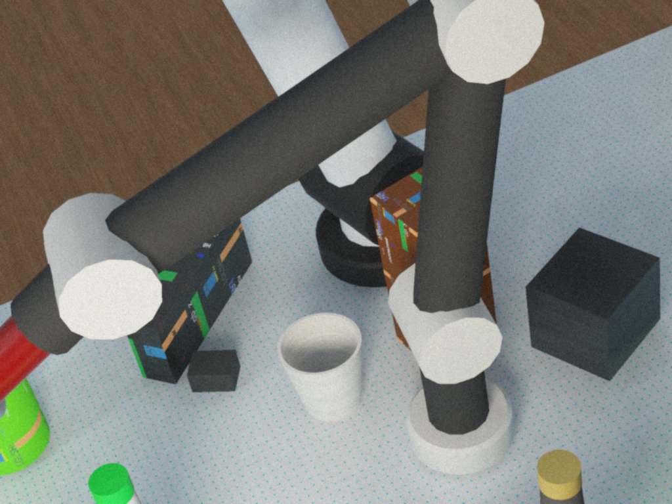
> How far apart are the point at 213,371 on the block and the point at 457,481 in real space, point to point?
10.7 inches
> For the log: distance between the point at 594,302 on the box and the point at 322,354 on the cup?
10.4 inches
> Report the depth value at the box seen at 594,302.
49.5 inches
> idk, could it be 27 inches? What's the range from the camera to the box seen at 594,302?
49.5 inches
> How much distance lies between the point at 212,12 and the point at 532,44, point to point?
103.9 inches
